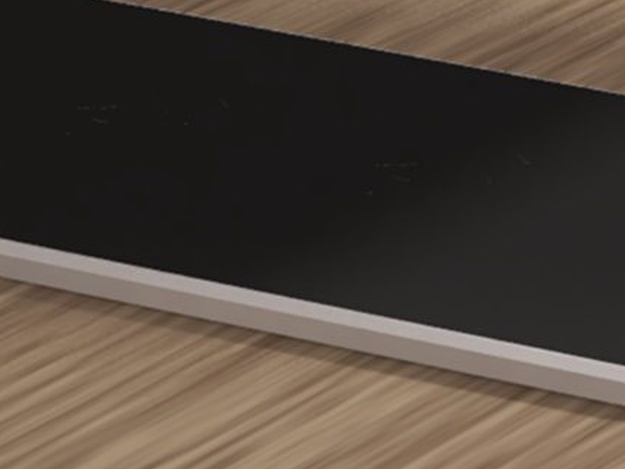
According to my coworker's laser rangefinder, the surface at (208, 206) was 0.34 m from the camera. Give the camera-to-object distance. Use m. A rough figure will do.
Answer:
0.34 m
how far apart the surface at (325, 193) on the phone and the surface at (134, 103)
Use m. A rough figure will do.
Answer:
0.03 m
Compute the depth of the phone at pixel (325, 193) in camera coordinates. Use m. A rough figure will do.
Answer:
0.34 m
